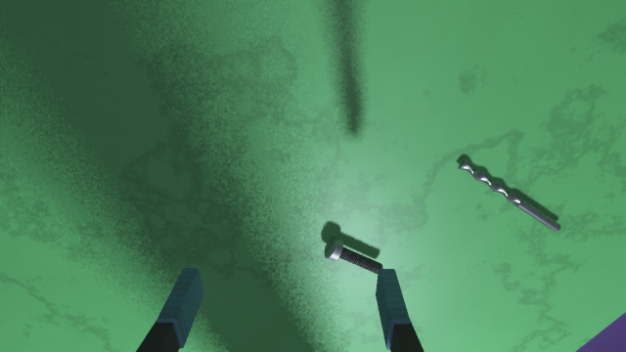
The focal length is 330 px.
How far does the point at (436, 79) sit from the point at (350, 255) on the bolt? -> Approximately 9.1 cm.
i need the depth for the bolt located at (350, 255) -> Approximately 16.6 cm.
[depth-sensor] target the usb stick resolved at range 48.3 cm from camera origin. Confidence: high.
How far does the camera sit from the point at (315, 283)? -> Approximately 18.6 cm.
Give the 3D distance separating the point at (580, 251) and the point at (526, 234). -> Approximately 3.7 cm.
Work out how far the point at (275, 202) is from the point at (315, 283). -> Approximately 5.9 cm.
